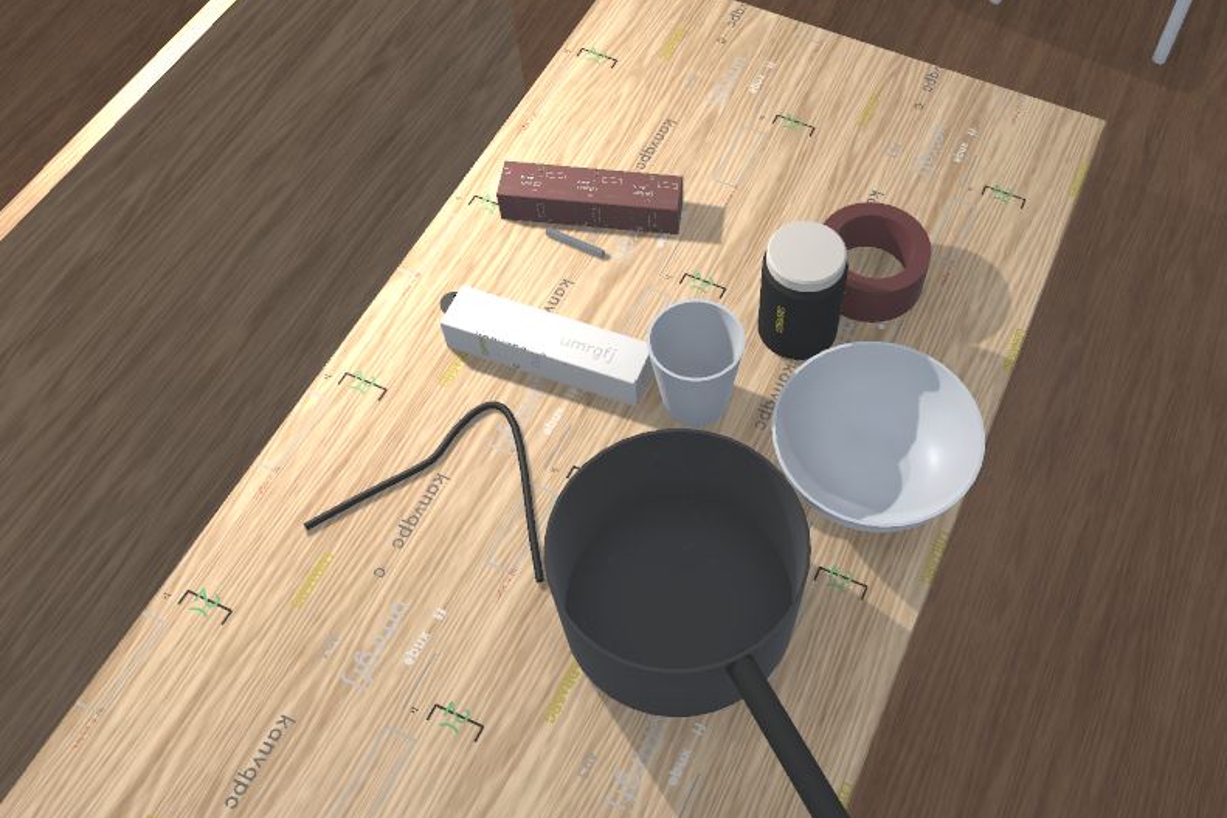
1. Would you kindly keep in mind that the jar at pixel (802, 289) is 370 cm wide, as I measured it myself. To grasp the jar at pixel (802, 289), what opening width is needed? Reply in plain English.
It looks closer to 7.3 cm, so I'd double-check that 370 cm.
